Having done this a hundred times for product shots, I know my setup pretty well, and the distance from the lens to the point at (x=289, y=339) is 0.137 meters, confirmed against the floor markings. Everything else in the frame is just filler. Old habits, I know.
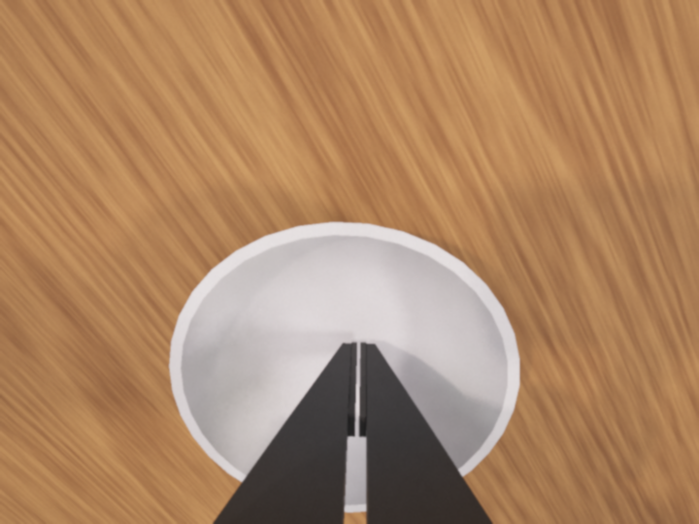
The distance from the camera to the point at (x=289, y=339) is 0.137 meters.
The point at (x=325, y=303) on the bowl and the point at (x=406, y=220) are 0.034 meters apart.
